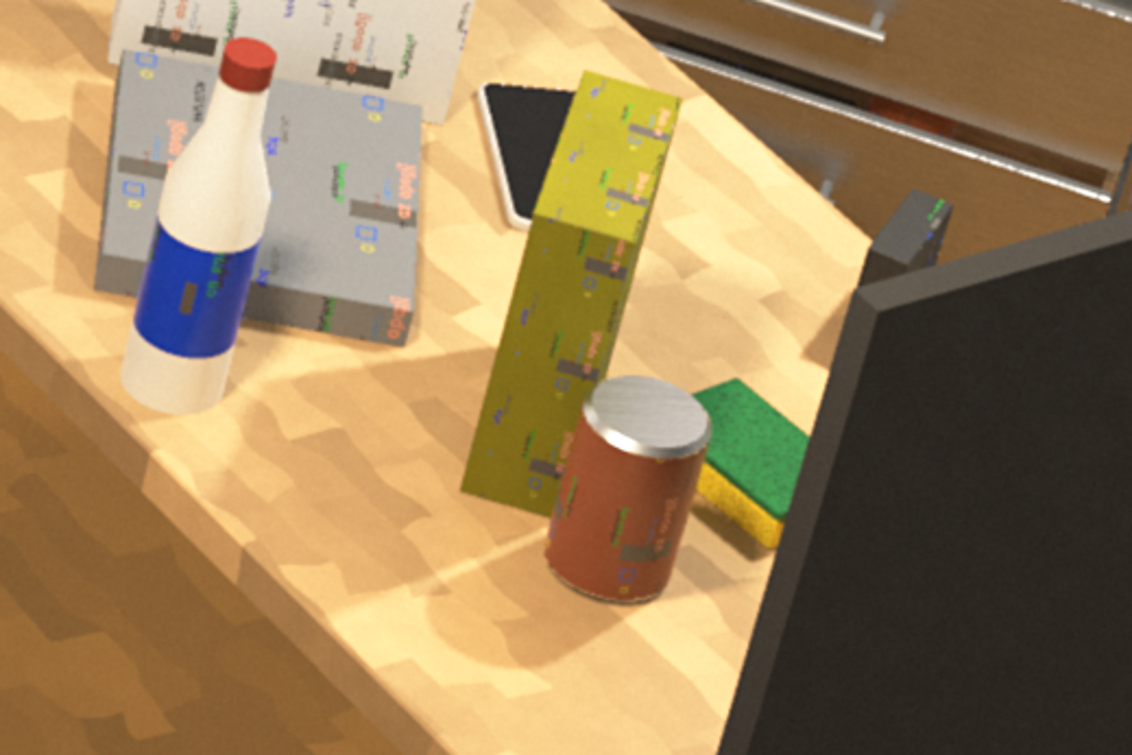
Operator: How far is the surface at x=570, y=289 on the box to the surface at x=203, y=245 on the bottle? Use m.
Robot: 0.21 meters
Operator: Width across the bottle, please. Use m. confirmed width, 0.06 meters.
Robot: 0.06 meters
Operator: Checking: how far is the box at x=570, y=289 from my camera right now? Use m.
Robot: 4.43 meters
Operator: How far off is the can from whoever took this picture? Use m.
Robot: 4.41 meters
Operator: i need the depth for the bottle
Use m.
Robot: 4.46 meters
